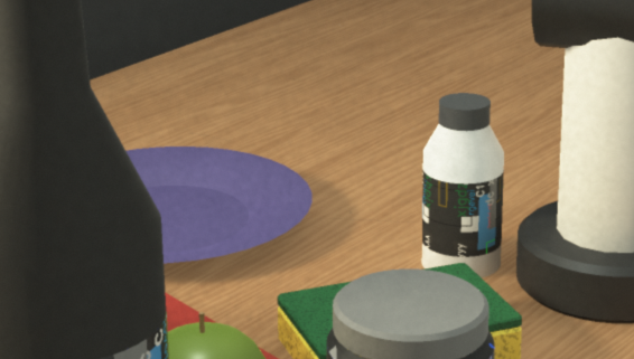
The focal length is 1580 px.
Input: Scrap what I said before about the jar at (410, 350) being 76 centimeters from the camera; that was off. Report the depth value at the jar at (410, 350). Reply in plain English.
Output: 65.1 centimeters.
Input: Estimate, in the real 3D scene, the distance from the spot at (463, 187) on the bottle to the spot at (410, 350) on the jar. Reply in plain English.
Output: It comes to 28.1 centimeters.
